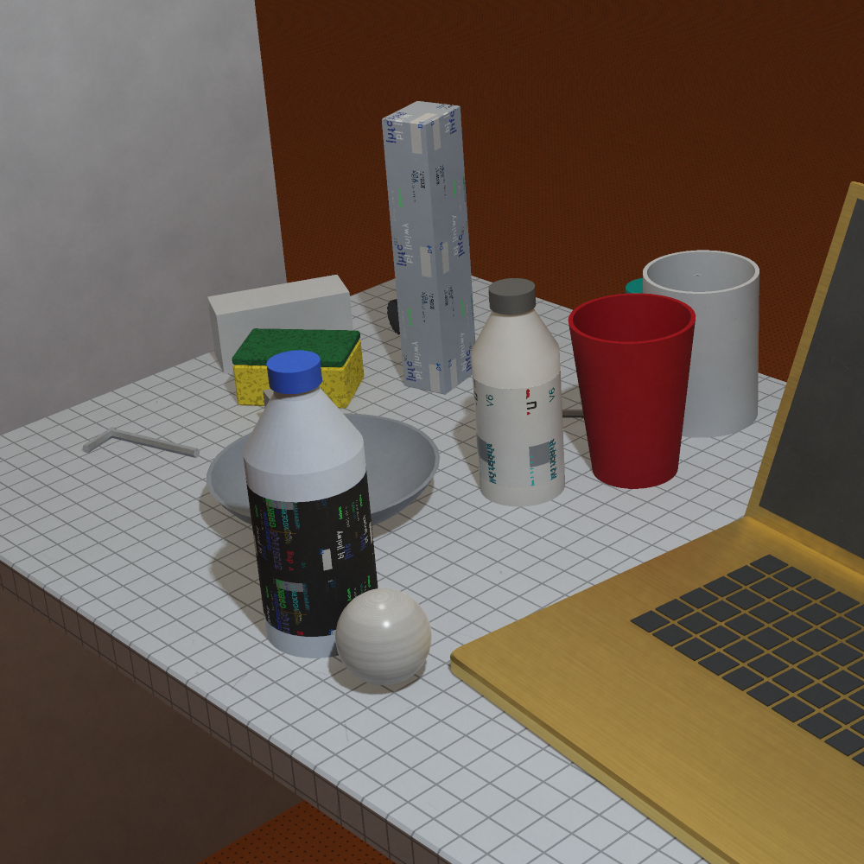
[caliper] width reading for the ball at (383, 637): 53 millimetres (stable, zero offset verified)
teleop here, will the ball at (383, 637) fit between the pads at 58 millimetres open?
yes
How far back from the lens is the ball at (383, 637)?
roughly 984 millimetres
